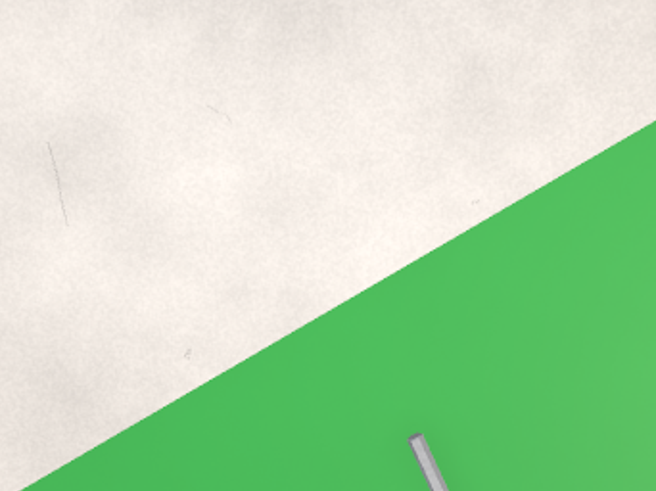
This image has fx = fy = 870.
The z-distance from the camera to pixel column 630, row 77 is 6.4 inches.
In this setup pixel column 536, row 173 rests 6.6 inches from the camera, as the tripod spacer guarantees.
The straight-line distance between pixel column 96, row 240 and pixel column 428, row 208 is 2.6 inches.
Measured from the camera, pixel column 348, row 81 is 6.6 inches away.
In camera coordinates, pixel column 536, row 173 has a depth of 6.6 inches.
